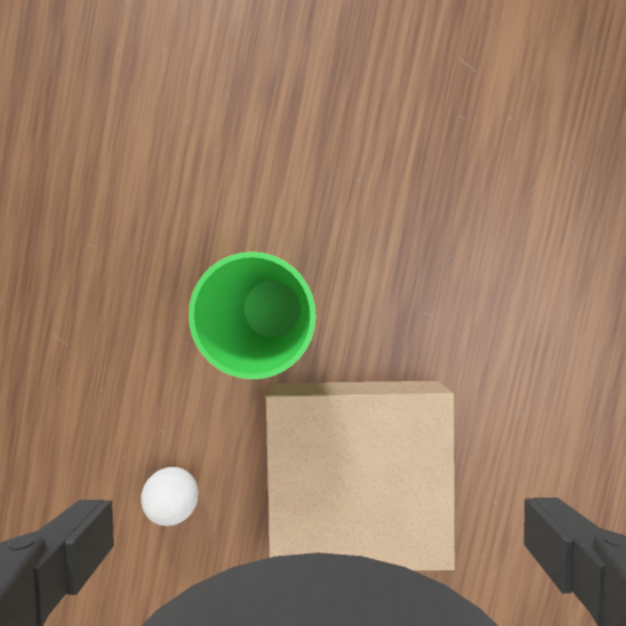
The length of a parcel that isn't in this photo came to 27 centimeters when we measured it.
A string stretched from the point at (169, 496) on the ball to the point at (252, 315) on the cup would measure 15 centimeters.
